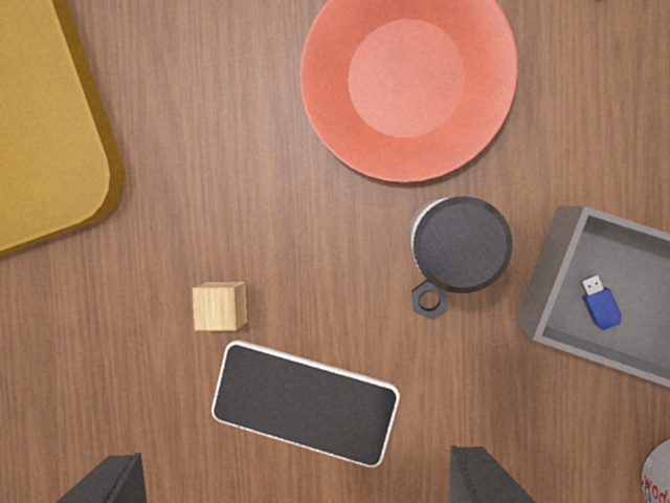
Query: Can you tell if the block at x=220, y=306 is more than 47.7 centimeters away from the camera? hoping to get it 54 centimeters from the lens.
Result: nope
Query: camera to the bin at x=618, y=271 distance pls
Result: About 40.1 centimeters from the camera.
